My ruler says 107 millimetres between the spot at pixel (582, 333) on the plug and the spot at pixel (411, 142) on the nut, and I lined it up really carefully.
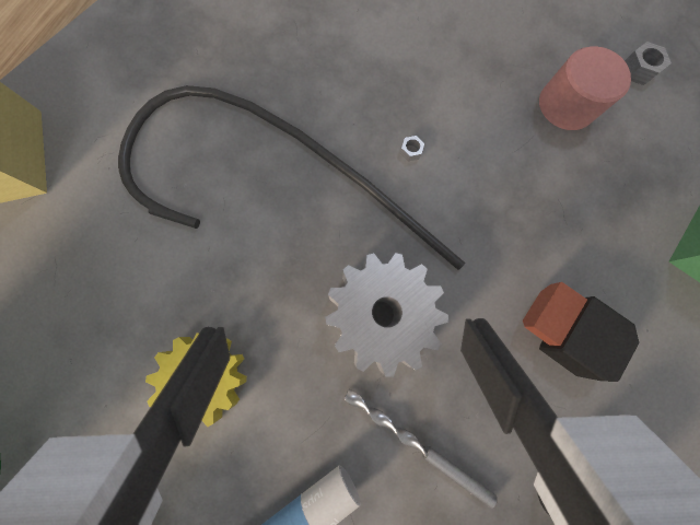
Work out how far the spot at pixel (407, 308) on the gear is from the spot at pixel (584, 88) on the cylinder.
~124 millimetres.
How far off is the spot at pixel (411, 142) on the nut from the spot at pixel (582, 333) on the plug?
107 millimetres.
